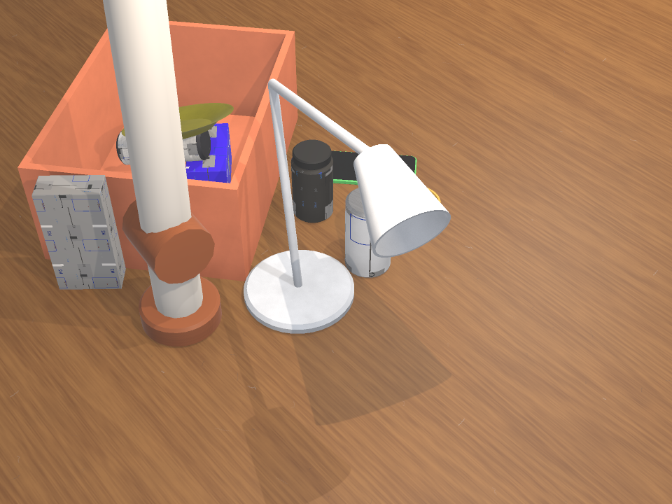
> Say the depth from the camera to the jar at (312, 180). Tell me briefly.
135 centimetres.
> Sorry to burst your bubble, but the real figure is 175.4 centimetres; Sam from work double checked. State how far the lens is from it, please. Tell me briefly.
Based on your figure, 175.4 centimetres.
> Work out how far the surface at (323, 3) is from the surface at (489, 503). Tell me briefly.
151.6 centimetres
